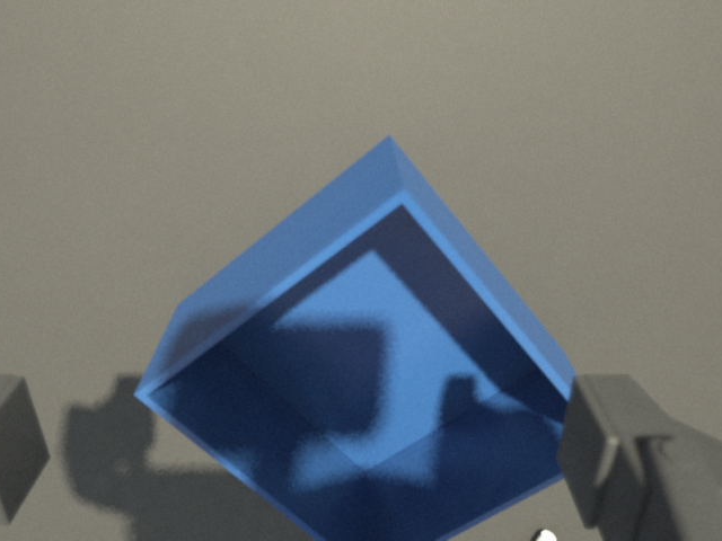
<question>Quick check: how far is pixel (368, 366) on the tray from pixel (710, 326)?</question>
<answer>Approximately 11 centimetres.</answer>
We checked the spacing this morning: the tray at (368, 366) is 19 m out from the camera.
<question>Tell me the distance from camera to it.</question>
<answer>That 19 m doesn't fit this picture. I'd estimate 19 centimetres.</answer>
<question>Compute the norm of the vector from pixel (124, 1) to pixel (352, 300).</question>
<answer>Straight line: 10 centimetres.</answer>
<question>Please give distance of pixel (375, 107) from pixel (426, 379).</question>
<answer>About 9 centimetres, straight-line.</answer>
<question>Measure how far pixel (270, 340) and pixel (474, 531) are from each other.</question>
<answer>Around 12 centimetres.</answer>
